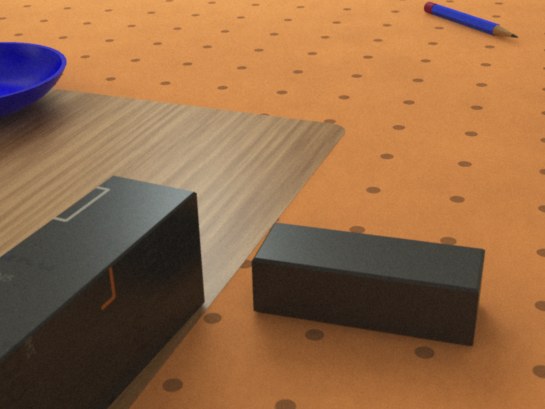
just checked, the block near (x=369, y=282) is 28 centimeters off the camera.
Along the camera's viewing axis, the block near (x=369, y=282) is 28 centimeters out.
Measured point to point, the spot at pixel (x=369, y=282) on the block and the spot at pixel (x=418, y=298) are 1.6 centimeters apart.
